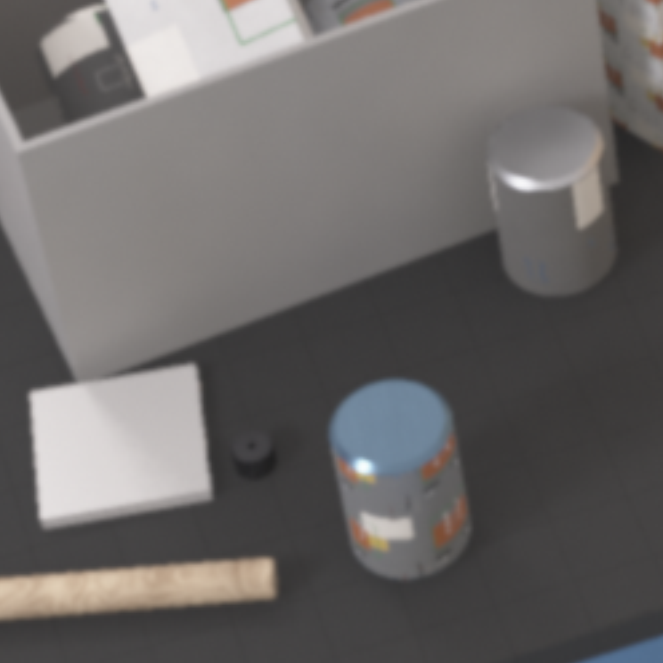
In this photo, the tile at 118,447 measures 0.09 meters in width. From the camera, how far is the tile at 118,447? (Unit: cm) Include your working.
True size = 9.0 cm, as given
Edges: (39, 460), (202, 432)
Apparent size = sqrt((202 - 39)^2 + (460 - 432)^2) = 165 px
Focal length ≈ 4340 px
Distance = focal length * true size / apparent size = 4340 * 9.0 / 165 = 236.7 cm
